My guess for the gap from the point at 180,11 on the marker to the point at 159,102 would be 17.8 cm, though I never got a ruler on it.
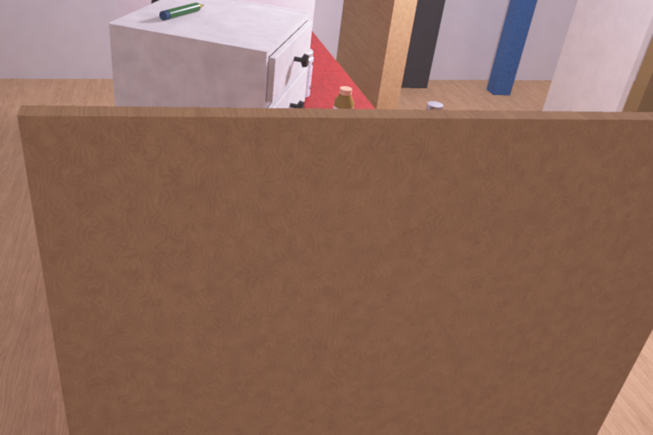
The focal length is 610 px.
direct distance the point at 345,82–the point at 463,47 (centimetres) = 281.1
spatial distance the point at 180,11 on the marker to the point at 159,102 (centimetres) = 18.4
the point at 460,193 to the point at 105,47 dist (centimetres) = 352.6
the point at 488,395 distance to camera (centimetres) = 78.8
